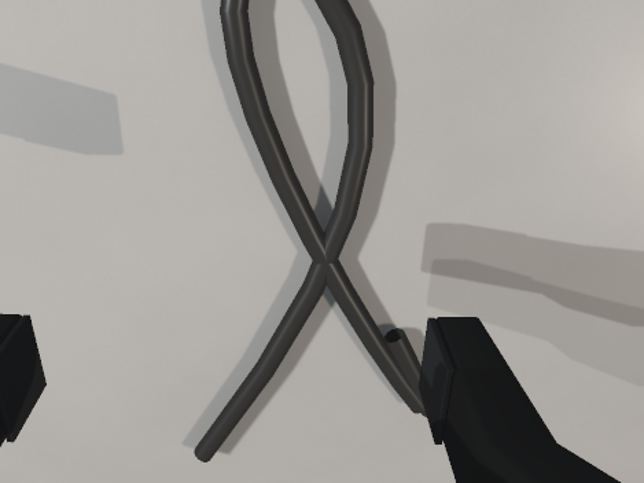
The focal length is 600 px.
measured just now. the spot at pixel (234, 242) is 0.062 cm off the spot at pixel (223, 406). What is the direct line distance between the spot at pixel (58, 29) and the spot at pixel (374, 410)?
Around 0.148 metres.
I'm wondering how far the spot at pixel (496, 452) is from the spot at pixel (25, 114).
That's roughly 0.139 metres.
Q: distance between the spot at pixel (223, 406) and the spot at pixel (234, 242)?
0.062 cm can't be right. It looks like about 0.062 metres.
